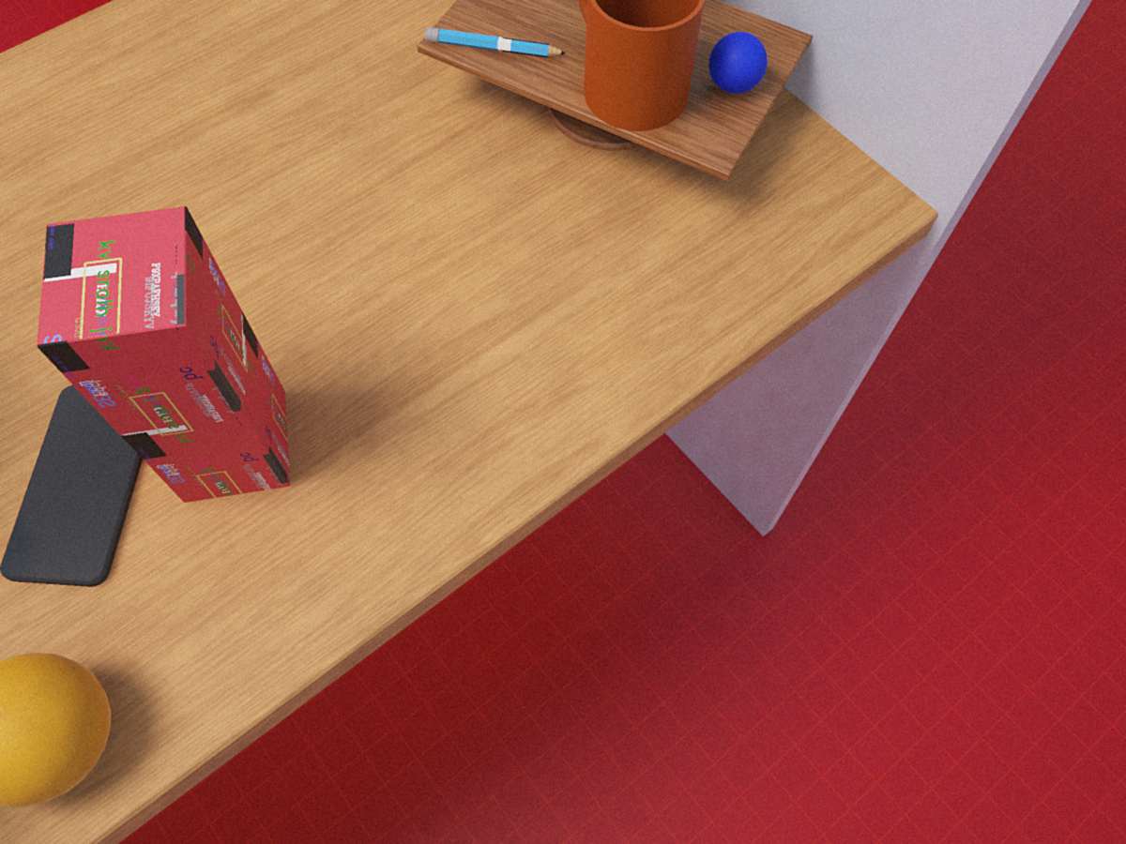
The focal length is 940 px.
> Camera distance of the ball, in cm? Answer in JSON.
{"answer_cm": 68.1}
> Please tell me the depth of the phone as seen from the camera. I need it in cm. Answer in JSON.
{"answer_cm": 62.4}
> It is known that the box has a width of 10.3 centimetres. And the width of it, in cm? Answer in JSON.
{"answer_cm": 10.3}
